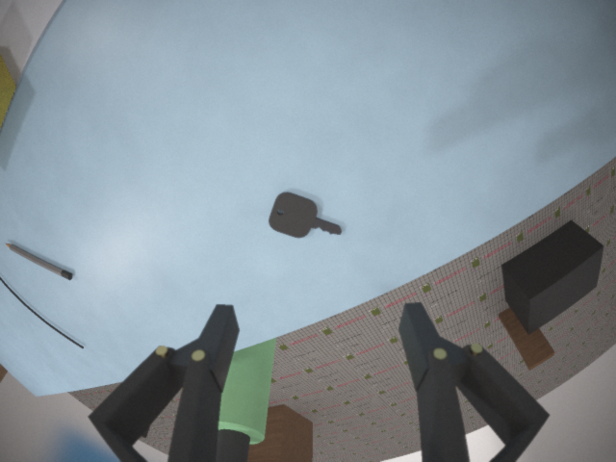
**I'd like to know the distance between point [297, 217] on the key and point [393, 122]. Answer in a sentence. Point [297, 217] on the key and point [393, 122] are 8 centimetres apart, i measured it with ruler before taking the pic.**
The Euclidean distance from point [297, 217] on the key to point [393, 122] measures 8 centimetres.

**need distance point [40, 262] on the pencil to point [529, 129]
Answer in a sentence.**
Going straight from point [40, 262] on the pencil to point [529, 129] covers 44 centimetres.

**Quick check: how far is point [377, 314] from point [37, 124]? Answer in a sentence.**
As the crow flies, point [377, 314] to point [37, 124] is 148 centimetres.

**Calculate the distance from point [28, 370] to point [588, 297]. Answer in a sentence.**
Measured point to point, point [28, 370] and point [588, 297] are 311 centimetres apart.

